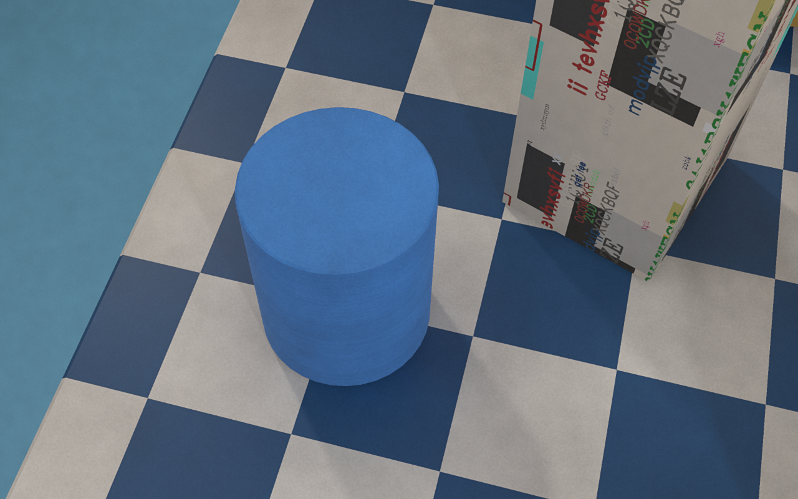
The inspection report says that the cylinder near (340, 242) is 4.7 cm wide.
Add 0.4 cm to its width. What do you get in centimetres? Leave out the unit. 5.1
